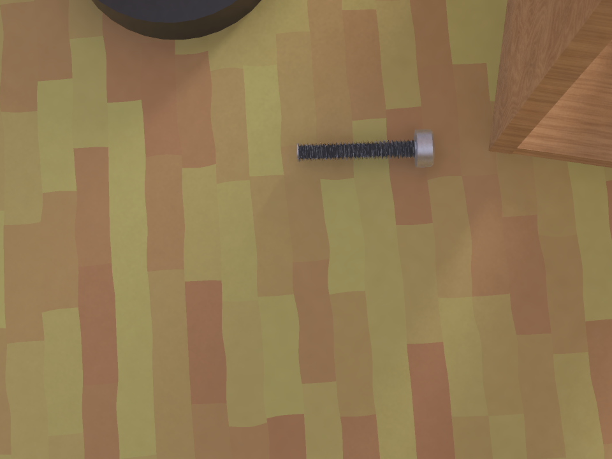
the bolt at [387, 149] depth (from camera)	445 mm
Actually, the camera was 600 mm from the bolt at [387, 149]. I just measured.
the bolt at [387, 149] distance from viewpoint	600 mm
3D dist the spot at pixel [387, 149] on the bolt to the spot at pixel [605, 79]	157 mm
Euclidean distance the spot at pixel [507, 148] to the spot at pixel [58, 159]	310 mm
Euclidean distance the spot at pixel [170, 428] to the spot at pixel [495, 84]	325 mm
